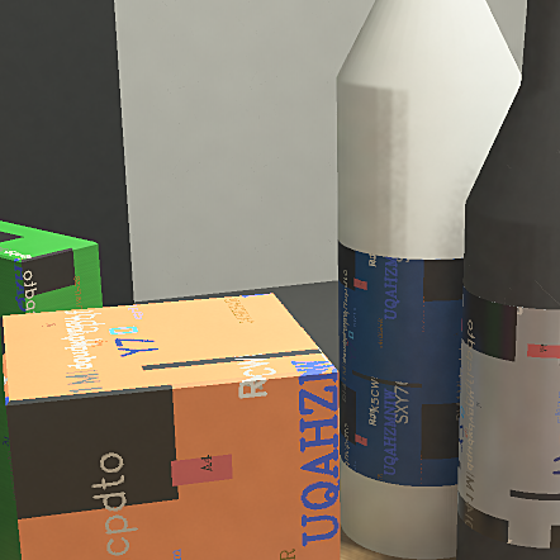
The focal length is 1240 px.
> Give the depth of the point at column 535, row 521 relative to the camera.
21 in
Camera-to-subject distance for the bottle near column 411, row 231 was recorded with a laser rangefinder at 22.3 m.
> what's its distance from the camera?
It looks closer to 22.3 in, so I'd double-check that 22.3 m.
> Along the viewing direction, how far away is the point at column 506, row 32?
142.4 in
